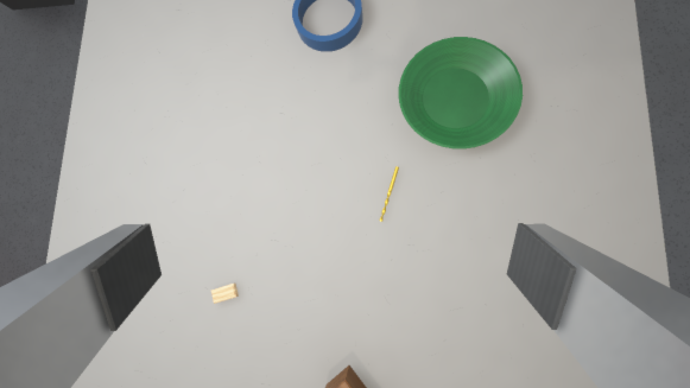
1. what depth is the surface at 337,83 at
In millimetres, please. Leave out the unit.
420
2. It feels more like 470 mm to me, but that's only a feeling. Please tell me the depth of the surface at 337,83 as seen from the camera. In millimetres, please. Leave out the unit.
420
